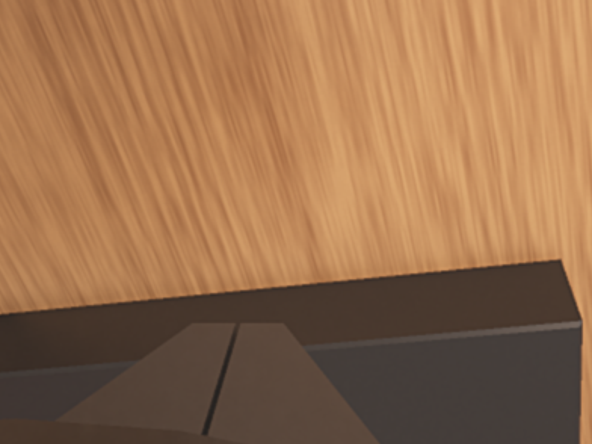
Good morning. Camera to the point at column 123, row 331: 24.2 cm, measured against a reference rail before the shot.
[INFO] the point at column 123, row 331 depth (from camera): 24.2 cm
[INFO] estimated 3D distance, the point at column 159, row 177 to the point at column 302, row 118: 4.5 cm
